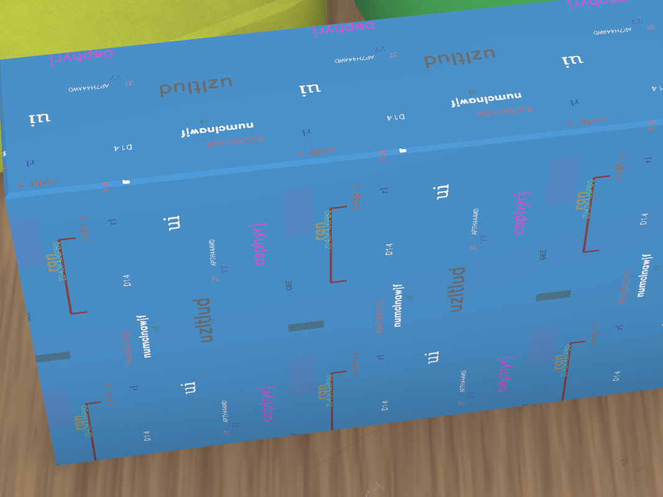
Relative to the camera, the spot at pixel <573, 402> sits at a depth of 18 inches.
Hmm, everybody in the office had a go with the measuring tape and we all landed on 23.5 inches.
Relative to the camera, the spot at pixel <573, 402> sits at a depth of 23.5 inches.
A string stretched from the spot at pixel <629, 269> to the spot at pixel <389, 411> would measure 3.4 inches.
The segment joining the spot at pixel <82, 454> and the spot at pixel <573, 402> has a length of 5.9 inches.
